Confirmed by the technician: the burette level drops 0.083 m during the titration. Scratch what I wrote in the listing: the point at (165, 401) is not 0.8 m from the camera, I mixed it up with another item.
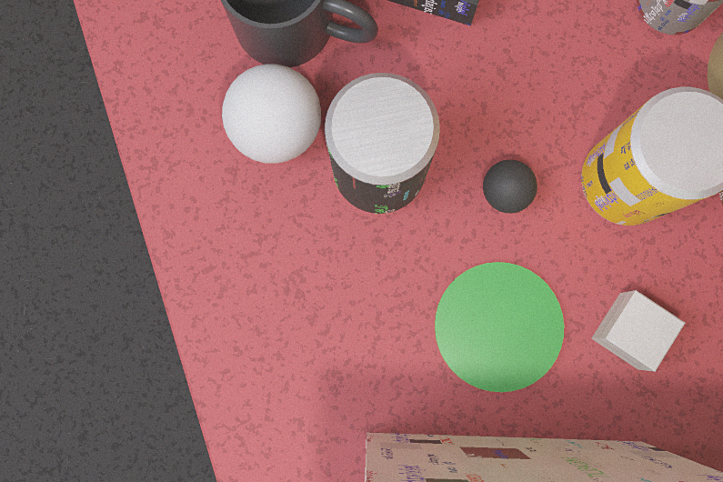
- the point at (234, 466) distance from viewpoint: 0.58 m
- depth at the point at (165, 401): 1.26 m
